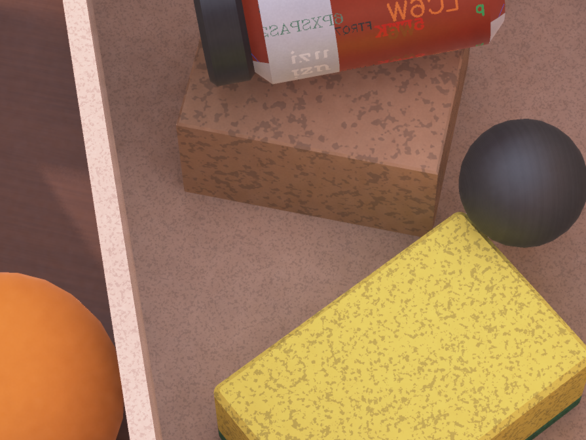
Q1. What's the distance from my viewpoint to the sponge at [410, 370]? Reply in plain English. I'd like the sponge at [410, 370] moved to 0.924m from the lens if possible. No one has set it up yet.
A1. The depth is 0.701m.

